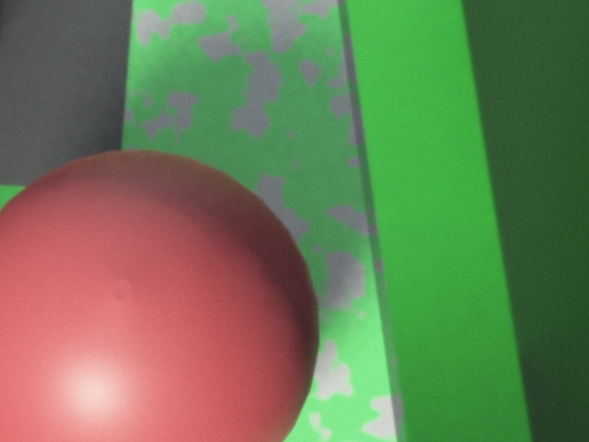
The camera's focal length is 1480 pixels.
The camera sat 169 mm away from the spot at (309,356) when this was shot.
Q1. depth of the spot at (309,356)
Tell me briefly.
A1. The answer is 169 mm.

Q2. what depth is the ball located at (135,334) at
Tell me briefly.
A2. It's 154 mm away.

